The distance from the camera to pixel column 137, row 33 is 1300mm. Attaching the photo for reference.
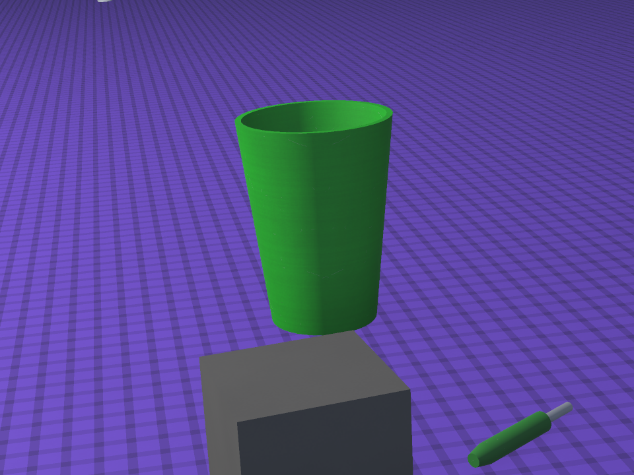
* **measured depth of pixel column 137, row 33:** 1300mm
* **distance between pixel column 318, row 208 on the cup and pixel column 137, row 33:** 943mm
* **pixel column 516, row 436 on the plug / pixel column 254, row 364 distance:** 84mm
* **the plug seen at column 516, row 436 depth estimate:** 334mm
